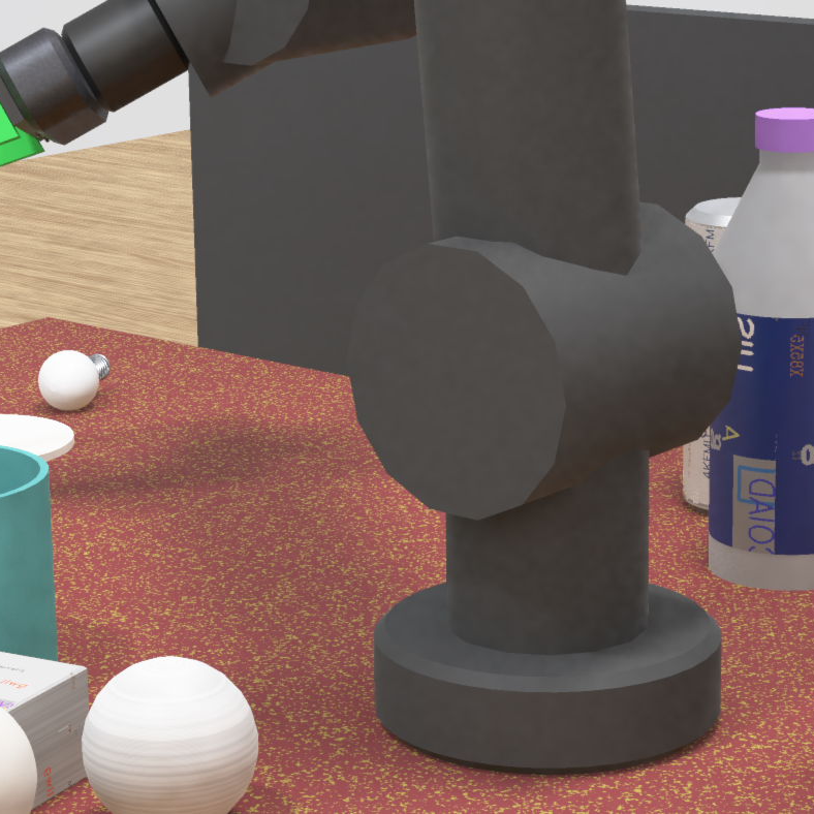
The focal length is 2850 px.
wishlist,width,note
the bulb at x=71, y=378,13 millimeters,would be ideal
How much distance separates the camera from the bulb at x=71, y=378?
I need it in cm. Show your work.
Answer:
True size ≈ 2.9 cm
Opposite edges: (46, 360), (95, 392)
Apparent size = √((95 - 46)² + (392 - 360)²) = 59 px
Distance = focal length · true size / apparent size = 2850 · 2.9 / 59 = 140.1 cm
